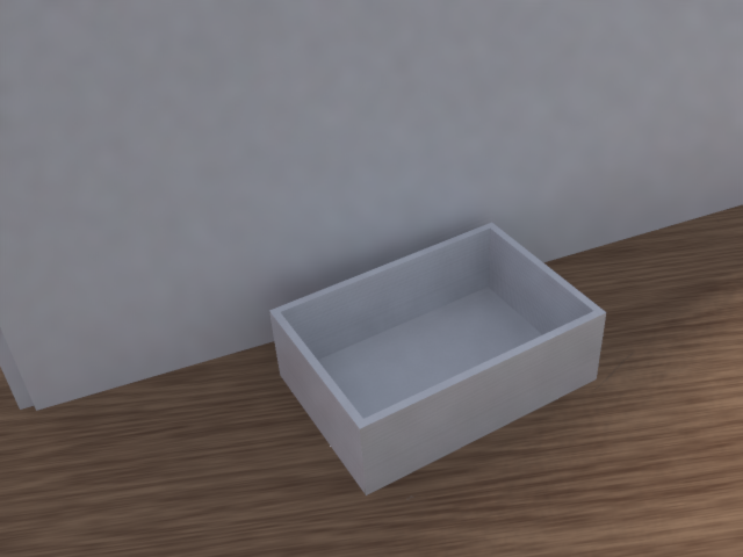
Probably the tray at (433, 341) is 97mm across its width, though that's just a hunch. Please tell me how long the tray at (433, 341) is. I'd put the tray at (433, 341) at 121mm.
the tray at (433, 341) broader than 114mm no
